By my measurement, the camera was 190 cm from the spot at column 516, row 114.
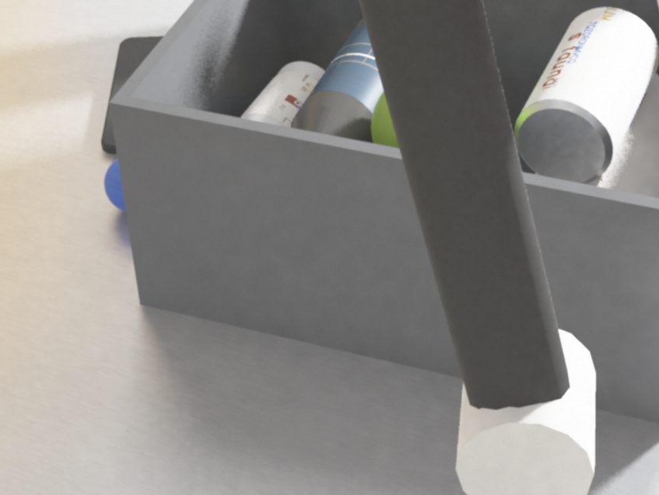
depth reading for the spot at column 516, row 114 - 190 cm
